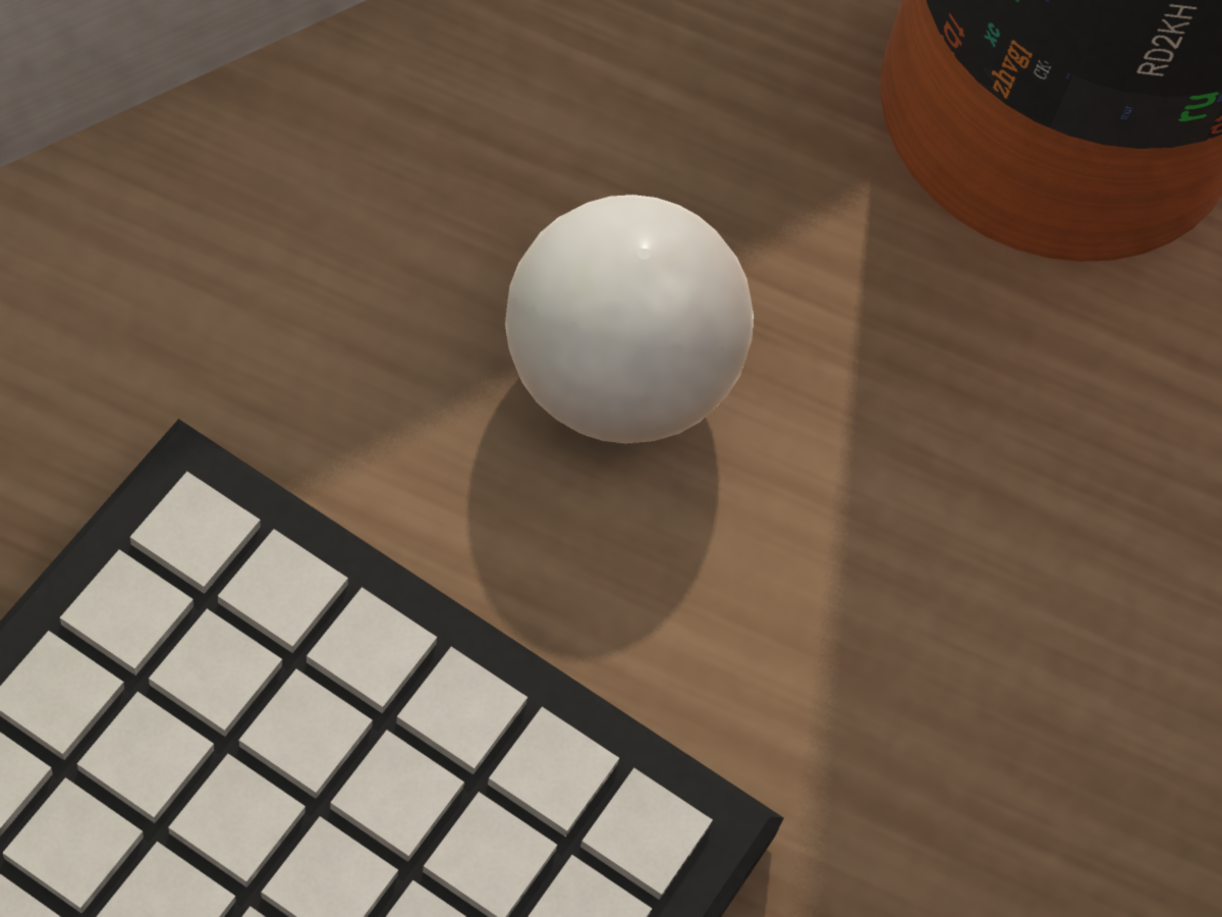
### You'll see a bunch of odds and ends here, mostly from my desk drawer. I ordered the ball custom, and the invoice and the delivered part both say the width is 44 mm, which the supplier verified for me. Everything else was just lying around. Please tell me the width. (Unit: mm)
44 mm

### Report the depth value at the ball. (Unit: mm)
452 mm

